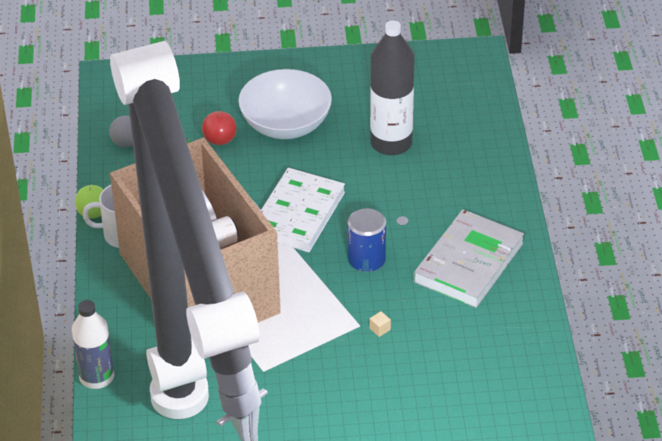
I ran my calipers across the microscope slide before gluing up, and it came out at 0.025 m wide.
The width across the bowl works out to 0.19 m.
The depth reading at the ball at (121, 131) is 4.01 m.
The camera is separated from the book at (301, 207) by 3.89 m.
